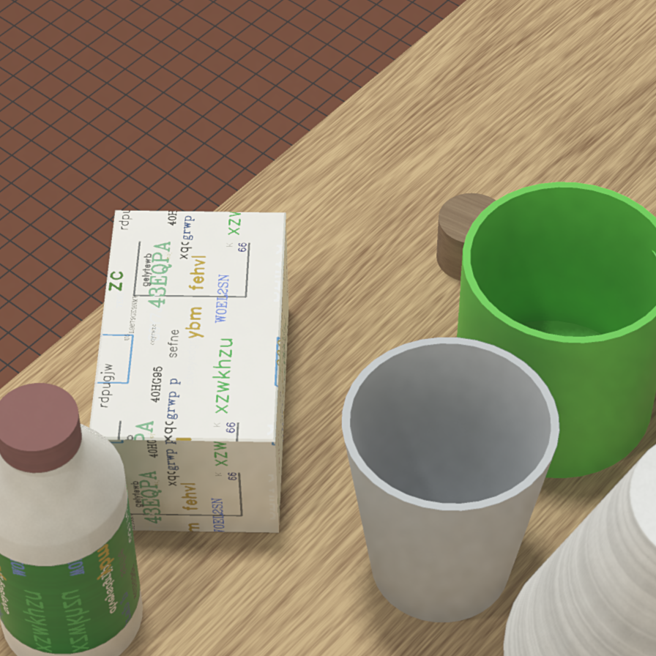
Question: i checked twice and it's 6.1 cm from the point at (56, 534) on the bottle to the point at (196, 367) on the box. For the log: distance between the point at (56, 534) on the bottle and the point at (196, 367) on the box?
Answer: Straight line: 6.1 cm.

